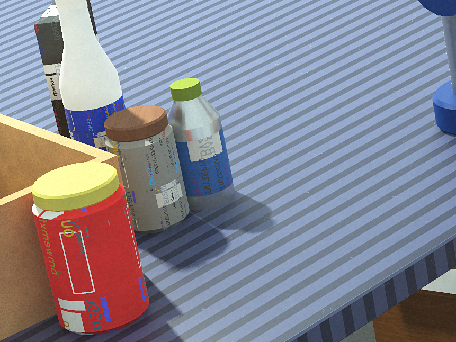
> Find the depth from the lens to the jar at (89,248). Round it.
5 feet
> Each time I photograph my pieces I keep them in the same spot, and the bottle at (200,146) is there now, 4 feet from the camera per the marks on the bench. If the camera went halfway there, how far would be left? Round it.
2 feet
